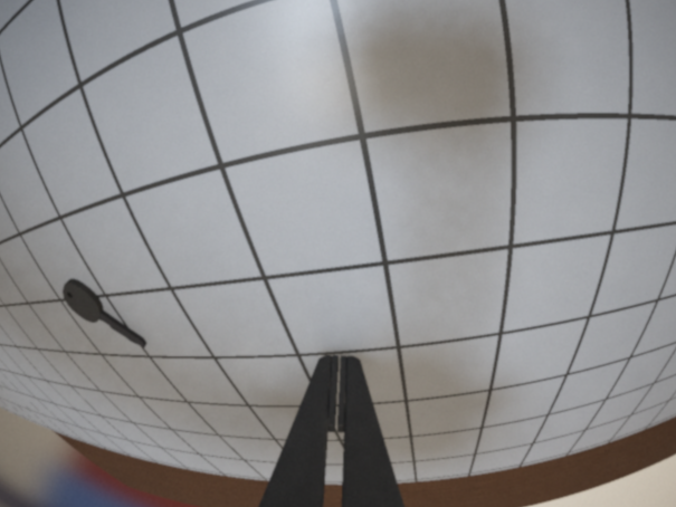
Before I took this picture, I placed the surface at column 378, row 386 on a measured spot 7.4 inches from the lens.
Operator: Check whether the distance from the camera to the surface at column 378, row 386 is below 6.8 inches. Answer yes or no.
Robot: No.
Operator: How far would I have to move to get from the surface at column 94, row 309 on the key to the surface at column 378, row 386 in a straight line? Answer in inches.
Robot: It comes to 6.9 inches.
